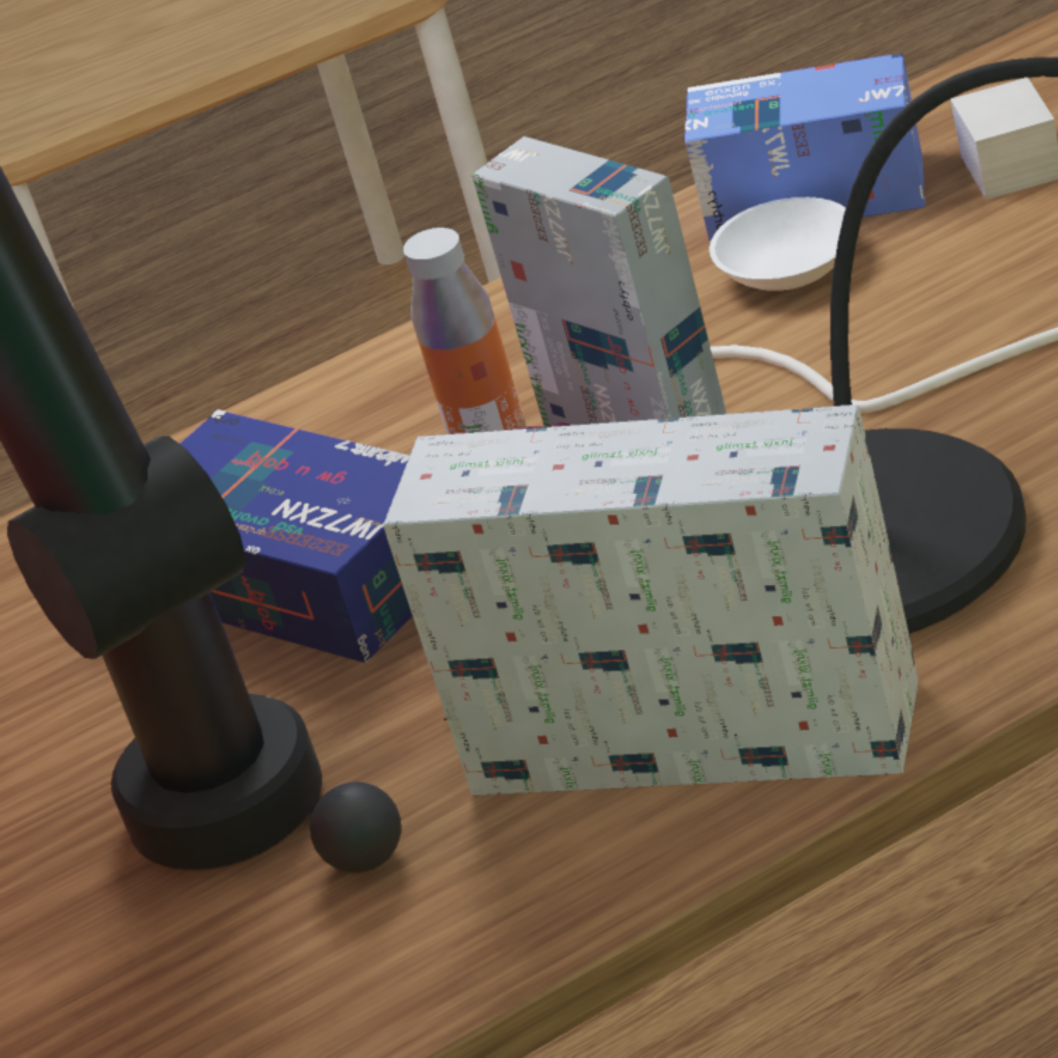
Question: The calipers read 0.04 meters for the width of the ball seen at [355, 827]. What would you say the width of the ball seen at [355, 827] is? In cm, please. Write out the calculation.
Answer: Real size ≈ 4.0 cm (as stated)
No estimate is needed, so the answer is 4.0 cm.
